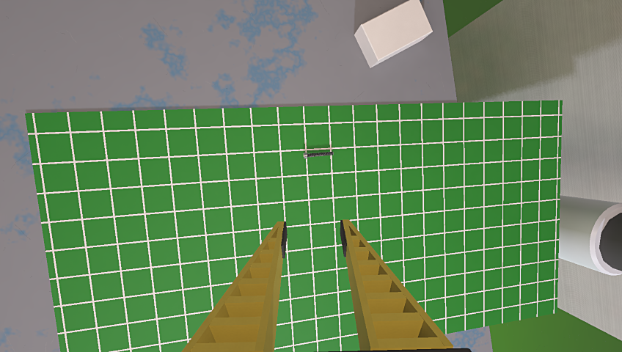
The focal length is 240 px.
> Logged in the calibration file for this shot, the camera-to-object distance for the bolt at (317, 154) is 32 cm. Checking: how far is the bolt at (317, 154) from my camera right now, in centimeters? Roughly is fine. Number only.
32
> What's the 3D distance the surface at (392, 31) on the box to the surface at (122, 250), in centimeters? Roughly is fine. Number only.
44
